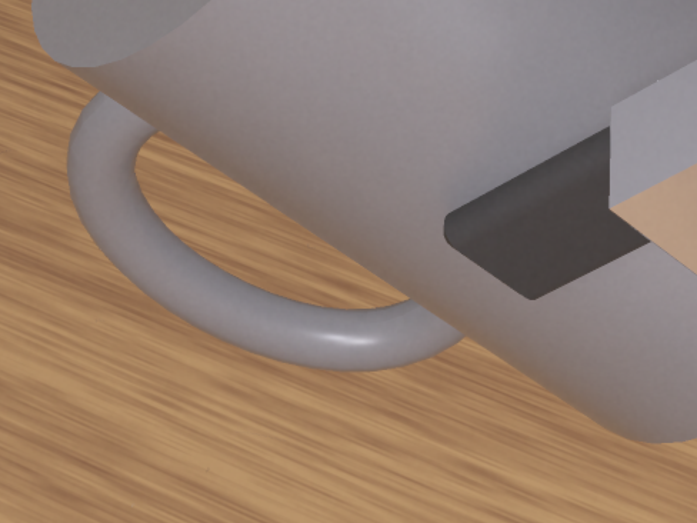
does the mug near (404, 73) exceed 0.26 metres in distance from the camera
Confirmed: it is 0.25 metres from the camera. no
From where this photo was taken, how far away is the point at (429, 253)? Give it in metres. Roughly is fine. 0.27
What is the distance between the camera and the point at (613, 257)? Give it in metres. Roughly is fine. 0.26
